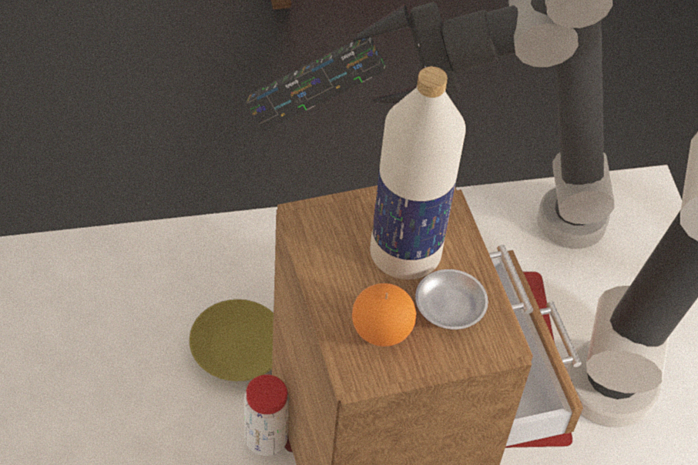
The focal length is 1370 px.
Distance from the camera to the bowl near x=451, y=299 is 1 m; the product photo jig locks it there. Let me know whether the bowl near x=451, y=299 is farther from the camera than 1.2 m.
no
